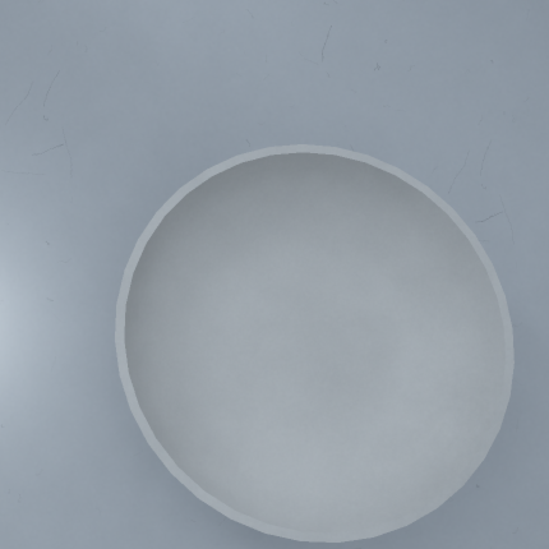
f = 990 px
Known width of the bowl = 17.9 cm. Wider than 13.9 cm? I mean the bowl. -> yes
